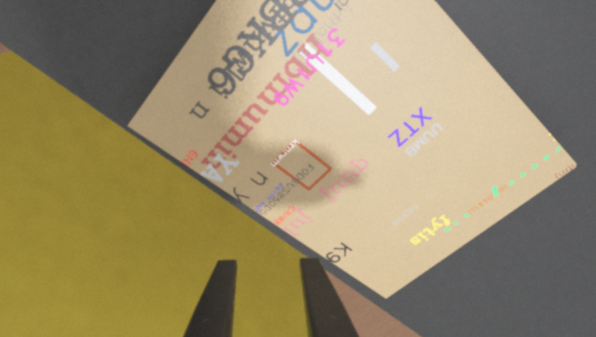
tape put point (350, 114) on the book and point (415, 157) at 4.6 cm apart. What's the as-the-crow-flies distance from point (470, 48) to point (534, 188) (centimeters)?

9.9

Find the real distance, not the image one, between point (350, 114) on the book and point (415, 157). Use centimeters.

4.6

